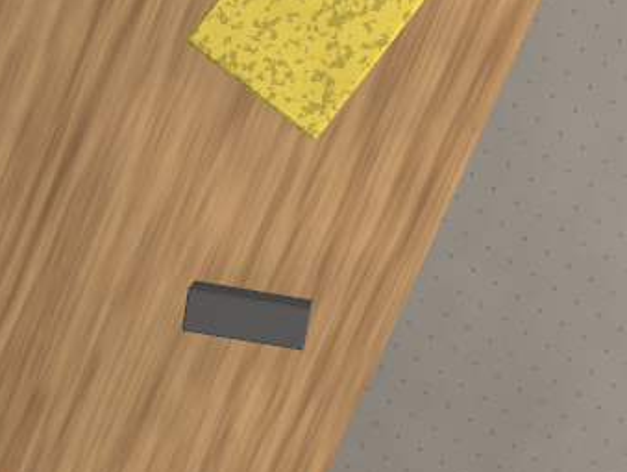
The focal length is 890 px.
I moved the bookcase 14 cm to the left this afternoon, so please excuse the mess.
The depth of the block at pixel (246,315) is 41 cm.
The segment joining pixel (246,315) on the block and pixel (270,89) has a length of 10 cm.
